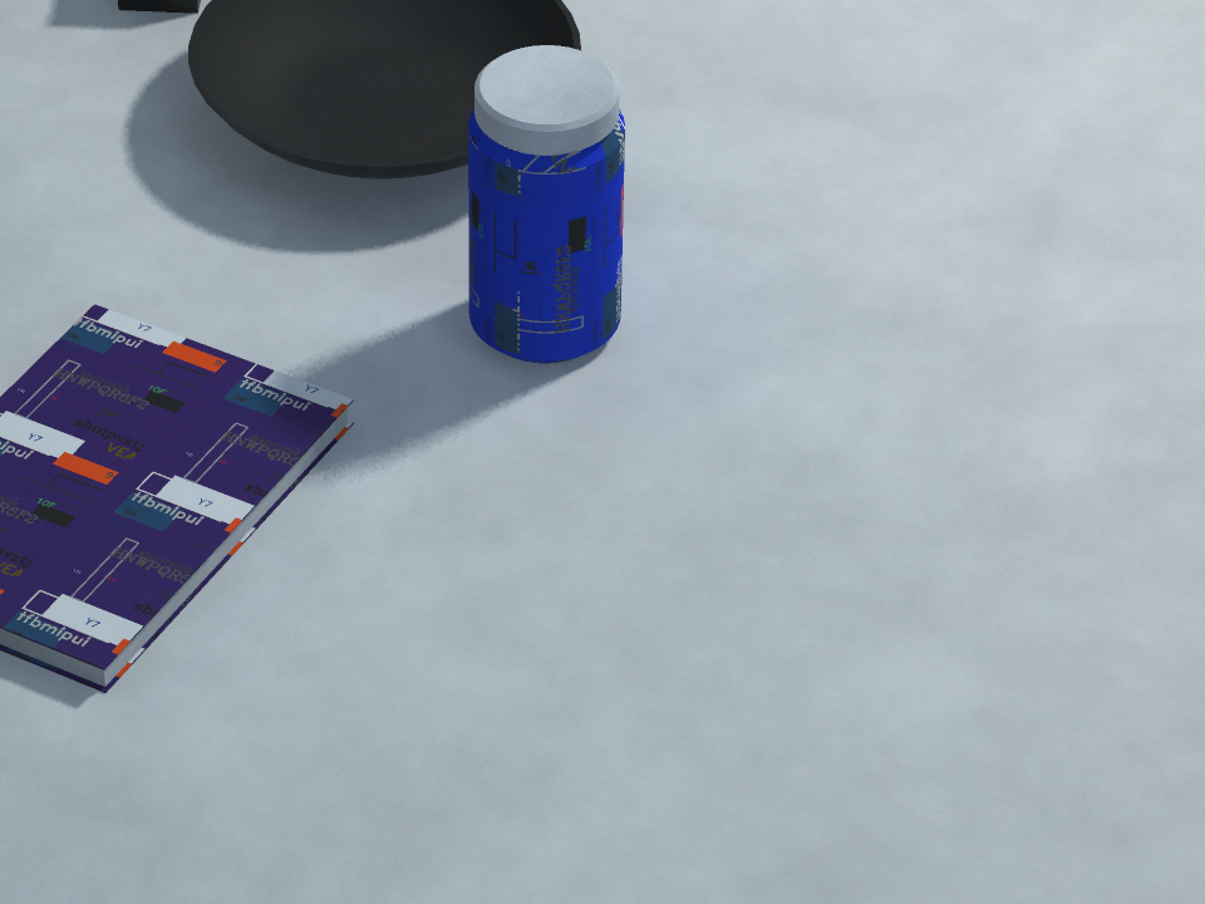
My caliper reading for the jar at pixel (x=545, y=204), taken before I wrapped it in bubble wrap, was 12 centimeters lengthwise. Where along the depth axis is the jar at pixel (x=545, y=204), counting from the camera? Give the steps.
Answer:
Real span = 12.0 cm, as given
Opposite edges: (546, 45), (546, 362)
Span in the image = 362 − 45 = 317 px
Focal length ≈ 4730 px
Depth = focal length × real span ÷ span in the image = 4730 × 12.0 ÷ 317 = 179.1 cm
